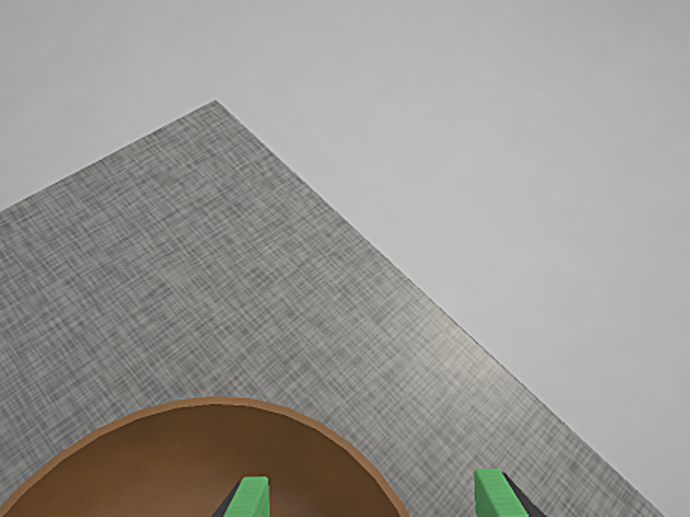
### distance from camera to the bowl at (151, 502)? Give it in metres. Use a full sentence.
In camera coordinates, the bowl at (151, 502) has a depth of 0.208 metres.

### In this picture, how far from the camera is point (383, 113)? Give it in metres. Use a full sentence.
Measured from the camera, point (383, 113) is 1.593 metres away.

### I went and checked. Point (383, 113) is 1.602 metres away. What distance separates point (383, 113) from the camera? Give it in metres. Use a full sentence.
In camera coordinates, point (383, 113) has a depth of 1.602 metres.

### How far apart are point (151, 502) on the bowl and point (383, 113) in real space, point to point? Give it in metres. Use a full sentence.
The distance from point (151, 502) on the bowl to point (383, 113) is 1.52 metres.

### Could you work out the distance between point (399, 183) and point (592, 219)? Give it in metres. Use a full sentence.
From point (399, 183) to point (592, 219) it is 0.588 metres.

